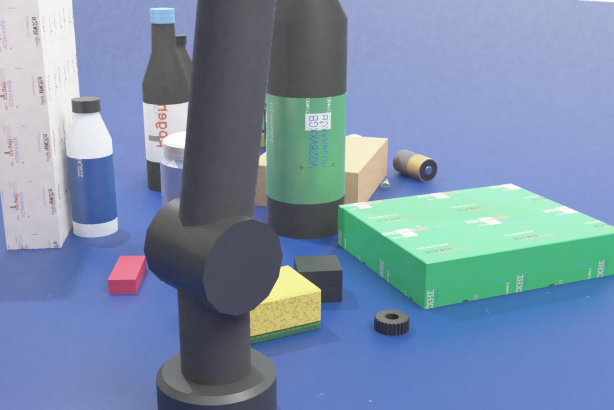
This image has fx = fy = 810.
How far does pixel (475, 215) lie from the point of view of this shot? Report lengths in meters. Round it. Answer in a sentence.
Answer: Pixel (475, 215) sits 0.83 m from the camera.
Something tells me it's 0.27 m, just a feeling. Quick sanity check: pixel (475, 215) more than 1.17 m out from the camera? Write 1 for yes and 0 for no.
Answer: 0
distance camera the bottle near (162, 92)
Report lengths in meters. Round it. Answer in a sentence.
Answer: In camera coordinates, the bottle near (162, 92) has a depth of 1.02 m.
